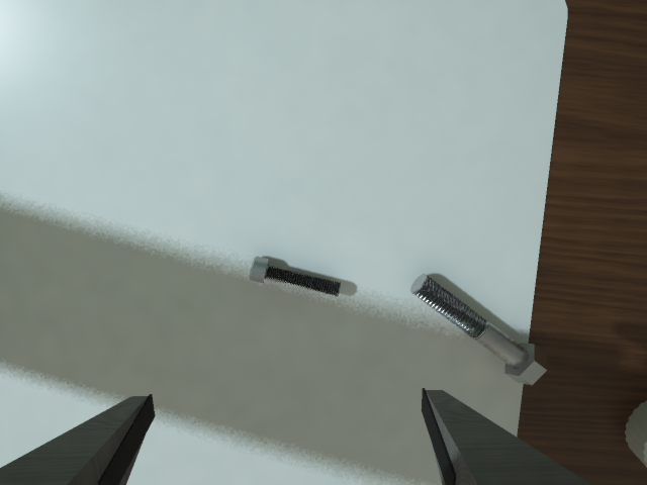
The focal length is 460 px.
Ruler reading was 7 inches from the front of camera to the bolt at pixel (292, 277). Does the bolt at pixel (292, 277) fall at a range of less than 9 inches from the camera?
Yes
